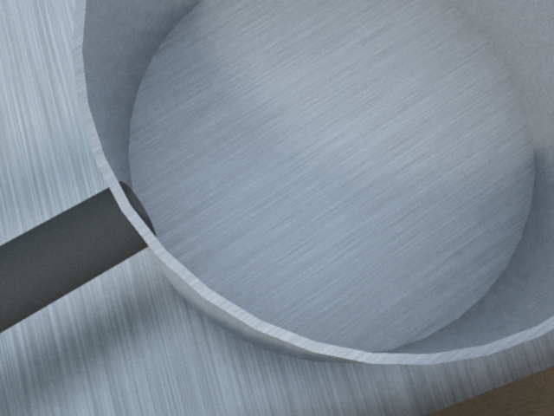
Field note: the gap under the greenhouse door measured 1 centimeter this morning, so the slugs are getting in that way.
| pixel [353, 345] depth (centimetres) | 32.9 |
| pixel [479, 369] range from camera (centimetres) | 33.6 |
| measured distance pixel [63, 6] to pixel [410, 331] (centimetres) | 21.8 |
